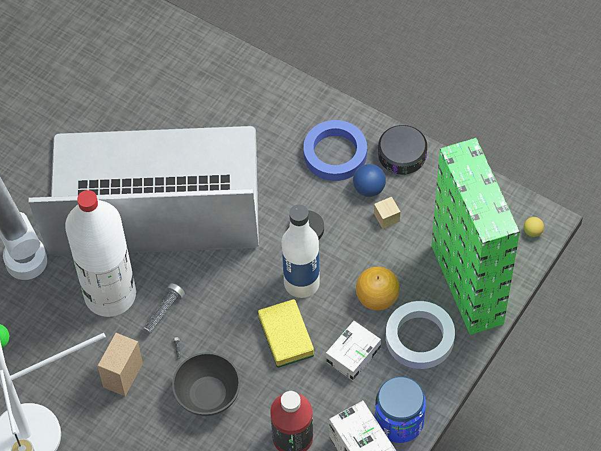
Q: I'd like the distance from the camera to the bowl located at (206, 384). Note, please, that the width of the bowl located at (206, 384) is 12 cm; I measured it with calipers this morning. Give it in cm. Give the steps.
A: Physical size ≈ 12.0 cm, as given
Opposite edges: (176, 369), (235, 398)
Size in the image = √((235 - 176)² + (398 - 369)²) = 66 px
Focal length ≈ 1790 px
Depth = focal length × physical size / size in the image = 1790 × 12.0 / 66 = 325.5 cm
